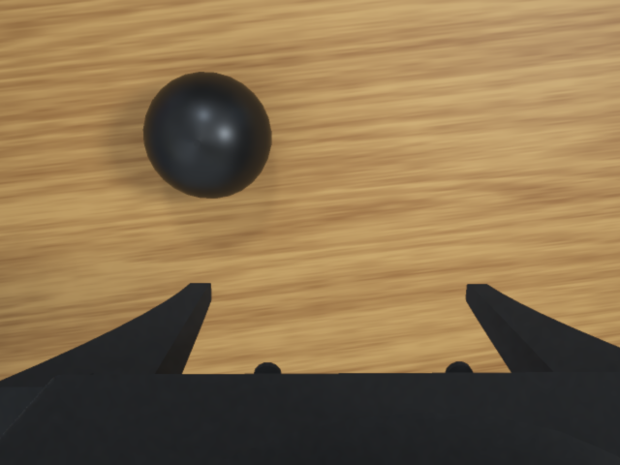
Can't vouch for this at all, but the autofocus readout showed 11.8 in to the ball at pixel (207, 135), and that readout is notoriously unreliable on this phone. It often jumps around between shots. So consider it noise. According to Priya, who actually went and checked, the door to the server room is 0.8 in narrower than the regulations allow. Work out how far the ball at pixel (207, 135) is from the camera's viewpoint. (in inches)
9.7 in
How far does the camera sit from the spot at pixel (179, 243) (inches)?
12.9 in
